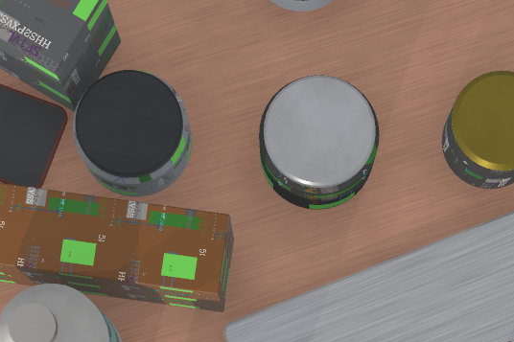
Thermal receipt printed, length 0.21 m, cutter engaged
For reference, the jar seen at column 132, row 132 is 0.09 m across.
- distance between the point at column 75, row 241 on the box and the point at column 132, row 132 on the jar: 0.12 m
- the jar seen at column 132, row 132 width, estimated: 0.09 m
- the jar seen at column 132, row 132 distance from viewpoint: 1.81 m
